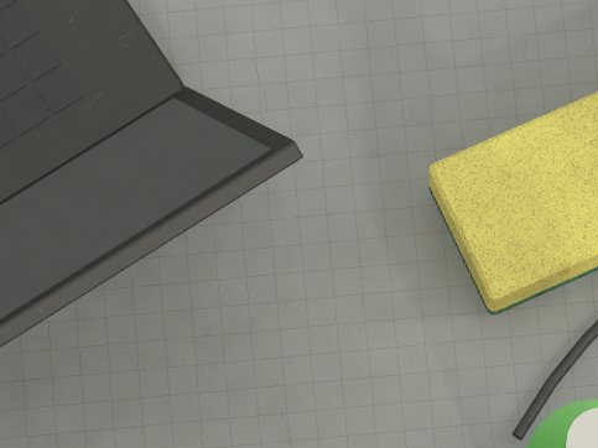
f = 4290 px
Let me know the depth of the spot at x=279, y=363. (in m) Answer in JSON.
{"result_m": 1.97}
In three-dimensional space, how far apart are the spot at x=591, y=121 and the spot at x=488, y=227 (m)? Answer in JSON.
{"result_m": 0.07}
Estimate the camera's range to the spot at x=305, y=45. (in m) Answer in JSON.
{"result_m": 2.01}
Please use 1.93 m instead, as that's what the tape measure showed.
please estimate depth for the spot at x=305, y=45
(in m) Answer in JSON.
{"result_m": 1.93}
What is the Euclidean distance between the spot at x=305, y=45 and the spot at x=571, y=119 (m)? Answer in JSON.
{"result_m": 0.13}
